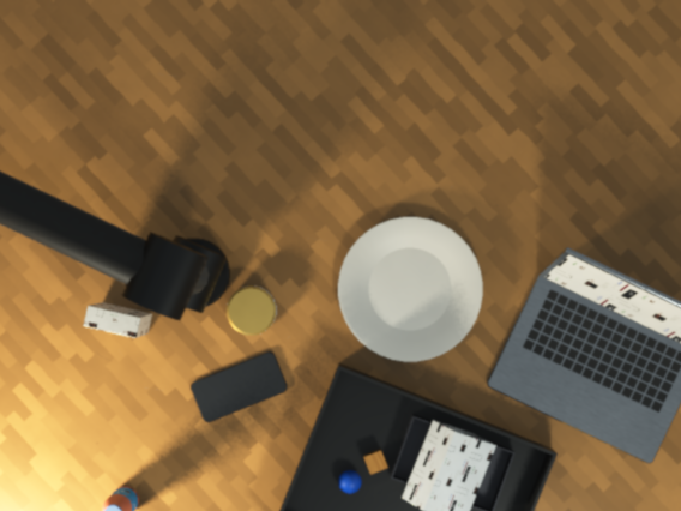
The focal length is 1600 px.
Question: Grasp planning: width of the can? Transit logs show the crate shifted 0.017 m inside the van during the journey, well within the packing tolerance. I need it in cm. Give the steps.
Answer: Distance ≈ 275.4 cm
Endpoints: (234, 293), (268, 327)
Size in the image = √((268 - 234)² + (327 - 293)²) = 48 px
Actual size = distance × size in the image / focal length = 275.4 × 48 / 1600 = 8.3 cm
